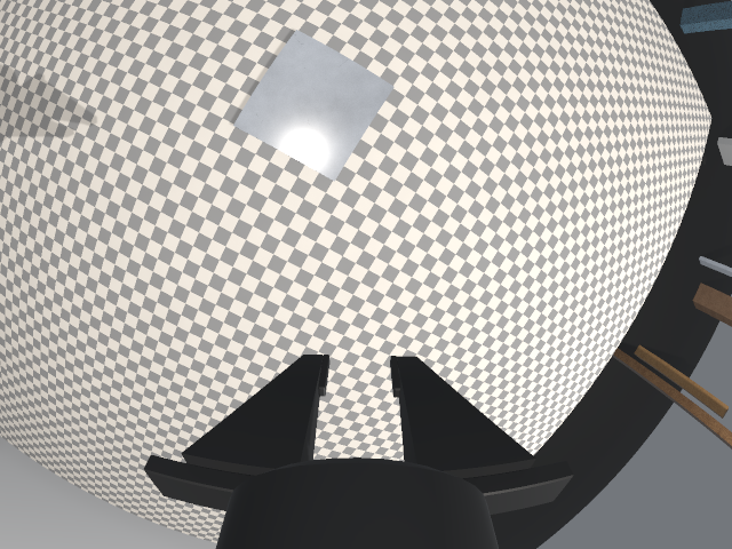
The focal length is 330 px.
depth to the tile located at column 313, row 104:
249 mm
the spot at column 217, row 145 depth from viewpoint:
247 mm
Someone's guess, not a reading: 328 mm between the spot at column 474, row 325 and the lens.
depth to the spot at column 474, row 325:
353 mm
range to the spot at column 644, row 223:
370 mm
